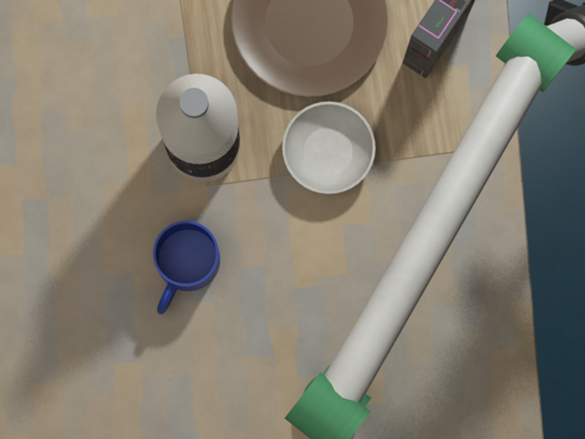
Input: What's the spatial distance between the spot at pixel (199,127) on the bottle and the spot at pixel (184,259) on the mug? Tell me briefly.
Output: About 1 foot.
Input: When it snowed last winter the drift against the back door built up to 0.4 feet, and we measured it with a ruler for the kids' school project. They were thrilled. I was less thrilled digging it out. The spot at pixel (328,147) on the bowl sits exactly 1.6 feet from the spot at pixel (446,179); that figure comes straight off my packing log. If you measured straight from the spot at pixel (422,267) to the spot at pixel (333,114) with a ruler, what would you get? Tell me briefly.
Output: 1.7 feet
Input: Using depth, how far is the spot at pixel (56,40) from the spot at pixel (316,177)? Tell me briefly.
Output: Straight line: 1.1 feet.
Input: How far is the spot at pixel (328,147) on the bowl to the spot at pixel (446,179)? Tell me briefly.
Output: Based on your figure, 1.6 feet.
